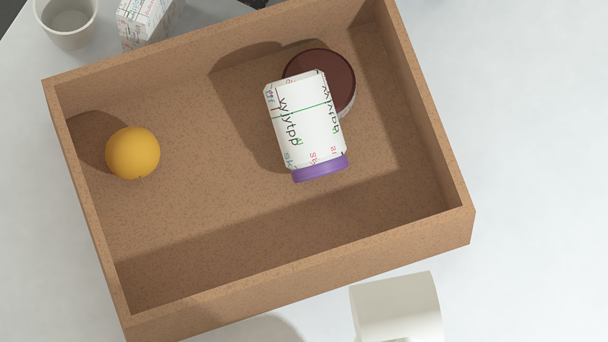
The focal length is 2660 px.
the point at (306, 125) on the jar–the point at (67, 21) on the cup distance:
0.3 metres.
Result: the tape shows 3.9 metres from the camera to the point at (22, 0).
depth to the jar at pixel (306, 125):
3 metres.
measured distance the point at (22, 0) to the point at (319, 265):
1.2 metres.
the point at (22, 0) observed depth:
3.9 metres.
